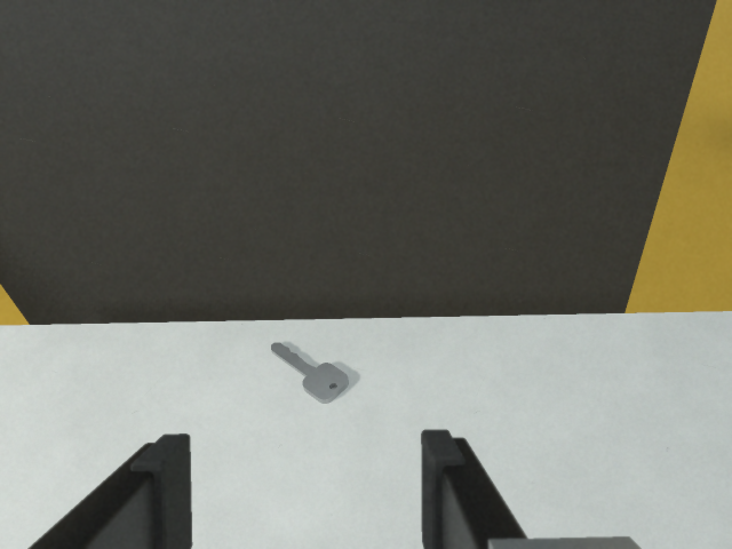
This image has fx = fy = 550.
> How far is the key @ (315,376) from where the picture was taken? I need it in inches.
11.2 in.
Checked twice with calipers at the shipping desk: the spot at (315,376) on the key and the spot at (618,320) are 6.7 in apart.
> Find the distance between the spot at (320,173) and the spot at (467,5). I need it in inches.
8 in.
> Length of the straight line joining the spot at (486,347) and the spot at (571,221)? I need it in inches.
12.6 in.
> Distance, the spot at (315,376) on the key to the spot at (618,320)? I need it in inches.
6.7 in.
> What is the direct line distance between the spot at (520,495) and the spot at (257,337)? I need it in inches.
6.6 in.
